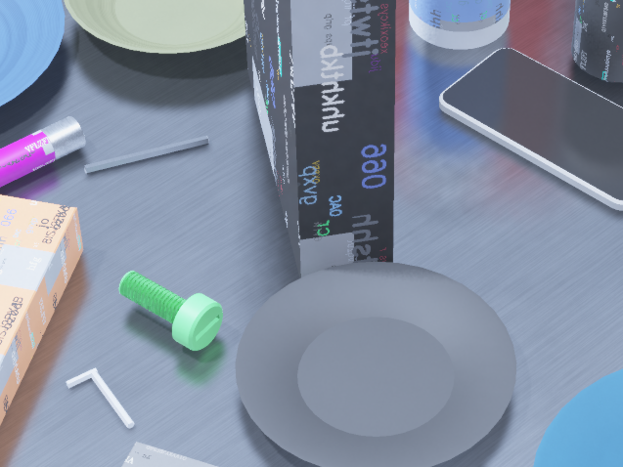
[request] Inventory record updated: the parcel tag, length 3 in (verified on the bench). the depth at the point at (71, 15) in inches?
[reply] 50
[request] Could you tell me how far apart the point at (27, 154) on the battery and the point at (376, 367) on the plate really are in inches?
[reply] 10
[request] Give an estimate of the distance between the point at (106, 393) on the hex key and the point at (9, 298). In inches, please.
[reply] 3
